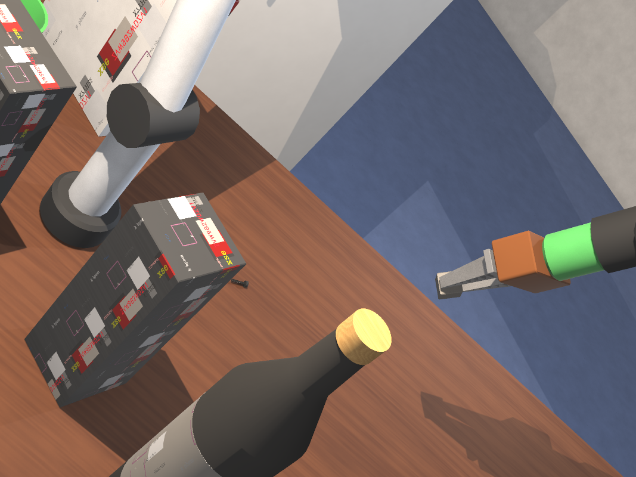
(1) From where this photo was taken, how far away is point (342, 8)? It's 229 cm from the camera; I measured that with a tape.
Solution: 229 cm
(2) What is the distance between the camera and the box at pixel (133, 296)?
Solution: 79.2 cm
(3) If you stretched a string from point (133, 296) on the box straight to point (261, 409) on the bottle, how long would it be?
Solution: 17.2 cm
